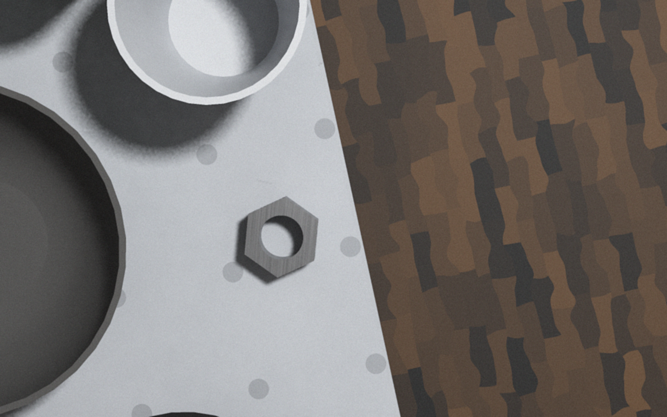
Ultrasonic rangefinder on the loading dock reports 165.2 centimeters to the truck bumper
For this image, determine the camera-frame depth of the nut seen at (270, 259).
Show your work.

Actual size ≈ 3.7 cm
Opposite edges: (244, 253), (318, 220)
Apparent size = √((318 - 244)² + (253 - 220)²) = 81 px
Focal length ≈ 1460 px
Distance from the camera = focal length · actual size / apparent size = 1460 · 3.7 / 81 = 66.7 cm
